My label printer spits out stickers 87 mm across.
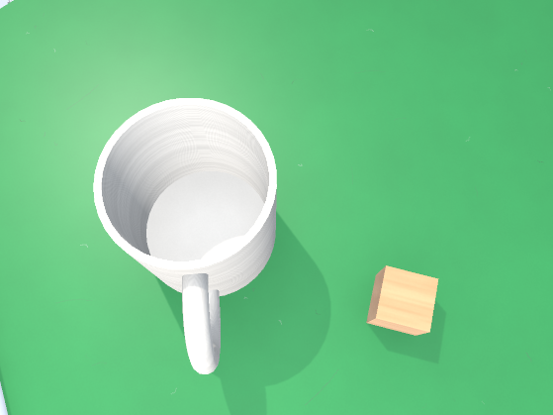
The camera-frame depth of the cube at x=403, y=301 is 236 mm.
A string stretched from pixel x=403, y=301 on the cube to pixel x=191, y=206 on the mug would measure 117 mm.
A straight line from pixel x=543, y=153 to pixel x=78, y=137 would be 259 mm long.
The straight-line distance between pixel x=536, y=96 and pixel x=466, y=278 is 118 mm.
